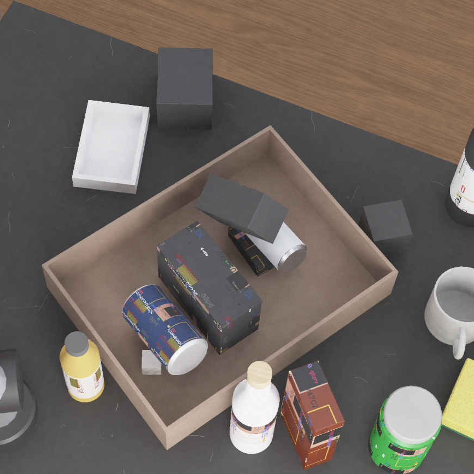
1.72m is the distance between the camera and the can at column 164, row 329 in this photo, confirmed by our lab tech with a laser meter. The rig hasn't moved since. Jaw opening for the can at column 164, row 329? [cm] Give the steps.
Distance from the camera ≈ 172.0 cm (as stated)
Endpoints: (146, 344), (182, 314)
Size in the image = √((182 - 146)² + (344 - 314)²) = 47 px
Focal length ≈ 1200 px
Real size = distance from the camera × size in the image / focal length = 172.0 × 47 / 1200 = 6.7 cm
